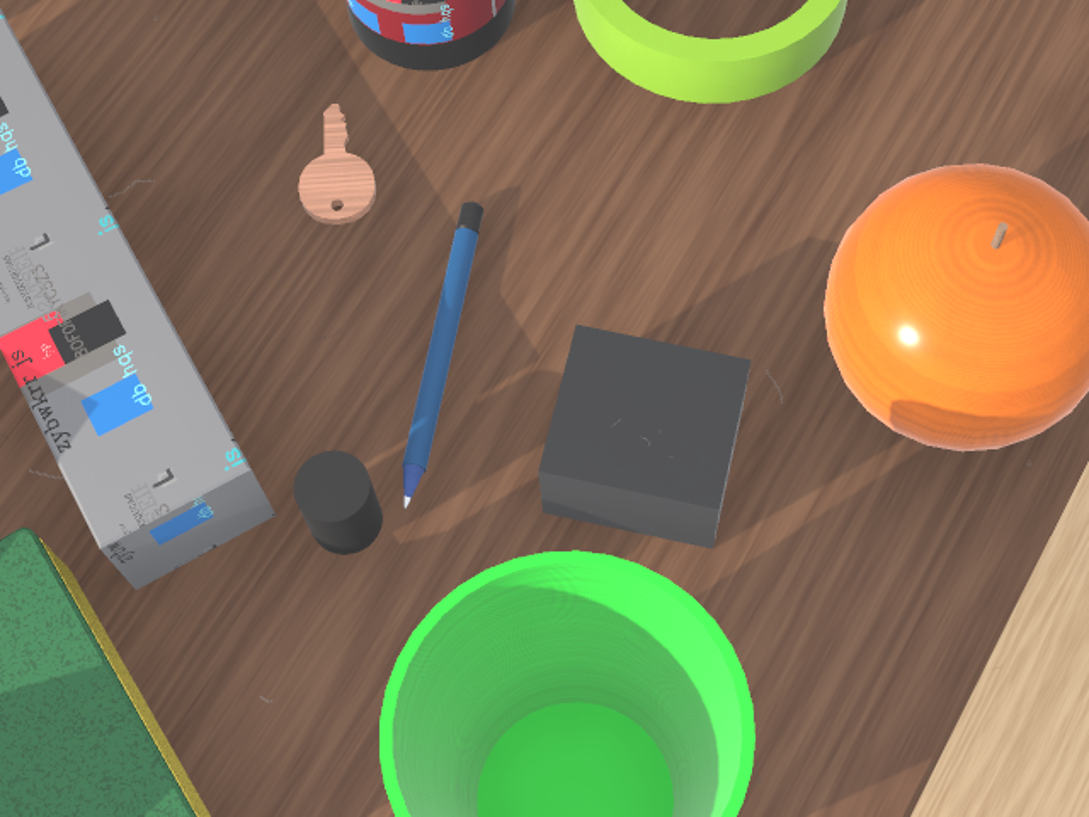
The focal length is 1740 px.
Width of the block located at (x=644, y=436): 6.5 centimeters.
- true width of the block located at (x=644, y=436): 6.5 centimeters
